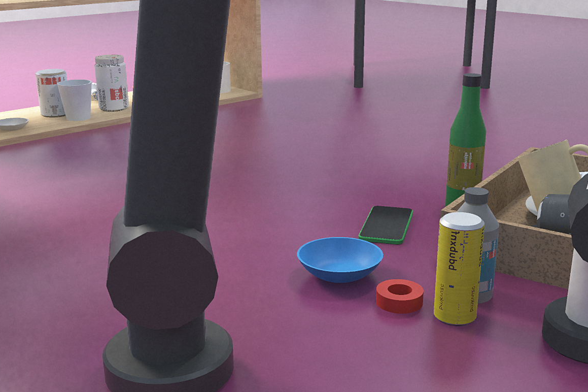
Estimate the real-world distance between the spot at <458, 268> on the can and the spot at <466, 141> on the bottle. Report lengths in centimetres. 41.2 cm
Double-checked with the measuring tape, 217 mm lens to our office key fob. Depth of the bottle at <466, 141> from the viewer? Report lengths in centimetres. 126.3 cm
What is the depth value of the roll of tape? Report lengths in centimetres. 97.4 cm
